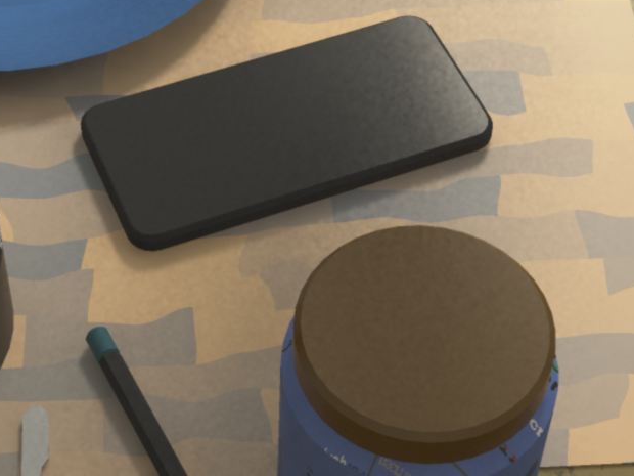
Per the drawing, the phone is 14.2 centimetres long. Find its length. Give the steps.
Physical size = 14.2 cm (given)
So the length is 14.2 cm.
